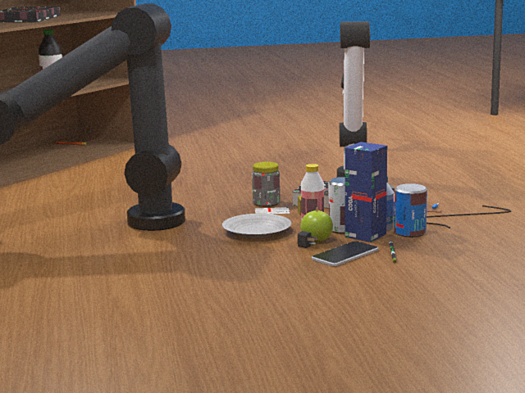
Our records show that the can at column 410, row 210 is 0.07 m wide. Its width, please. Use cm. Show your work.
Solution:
Physical span = 7.0 cm (from the question)
There's nothing to calculate: the width is 7.0 cm.
